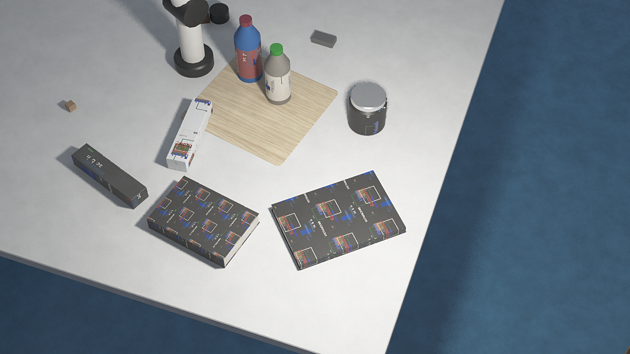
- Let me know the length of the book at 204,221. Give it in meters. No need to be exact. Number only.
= 0.2
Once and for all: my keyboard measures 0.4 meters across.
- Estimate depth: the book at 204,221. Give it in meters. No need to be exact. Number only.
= 2
